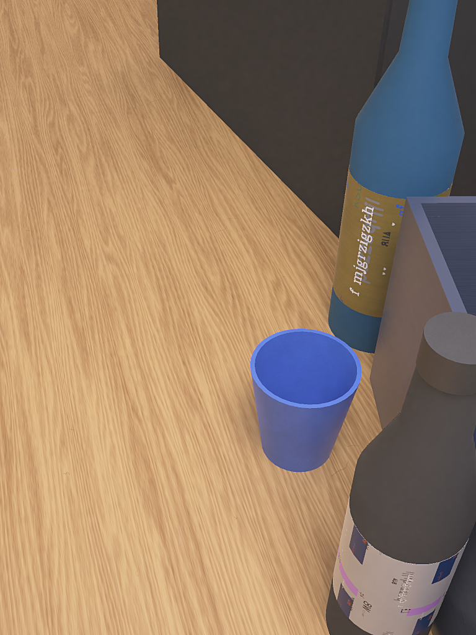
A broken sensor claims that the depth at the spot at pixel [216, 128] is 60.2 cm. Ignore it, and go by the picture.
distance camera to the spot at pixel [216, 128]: 90.3 cm
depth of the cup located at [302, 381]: 53.3 cm
